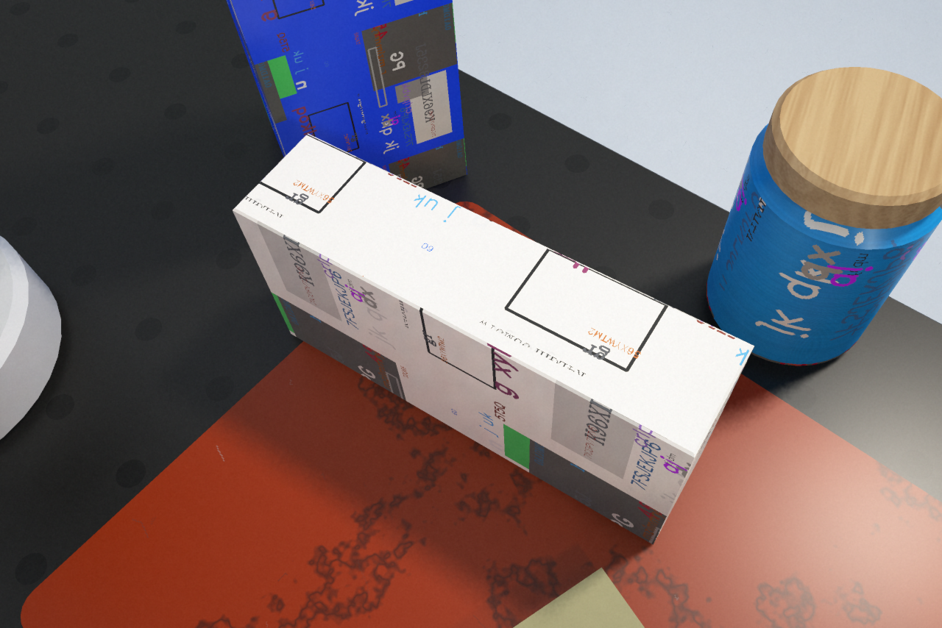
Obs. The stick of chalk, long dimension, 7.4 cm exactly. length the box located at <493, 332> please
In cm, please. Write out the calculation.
Distance from the camera ≈ 24.7 cm
Edges: (232, 210), (705, 446)
Size in pixels = √((705 - 232)² + (446 - 210)²) = 529 px
Focal length ≈ 820 px
Real size = distance from the camera · size in pixels / focal length = 24.7 · 529 / 820 = 15.9 cm
